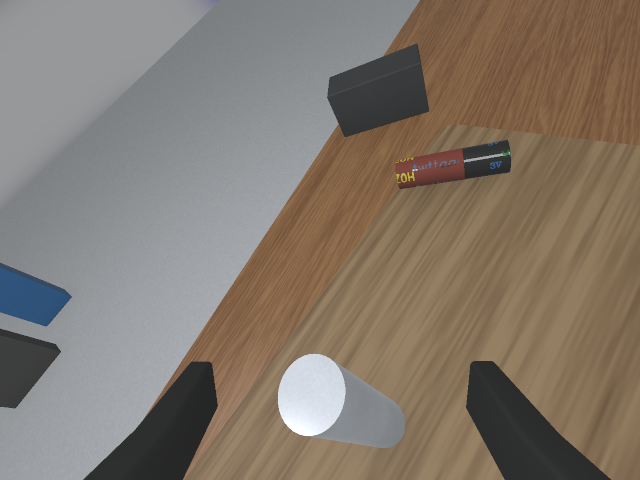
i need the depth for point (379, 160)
26.3 cm
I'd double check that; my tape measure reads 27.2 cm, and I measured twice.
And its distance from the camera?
27.2 cm
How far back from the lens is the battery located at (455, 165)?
21.1 cm
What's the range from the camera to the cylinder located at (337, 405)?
9.1 cm
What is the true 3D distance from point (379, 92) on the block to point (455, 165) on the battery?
10.4 cm
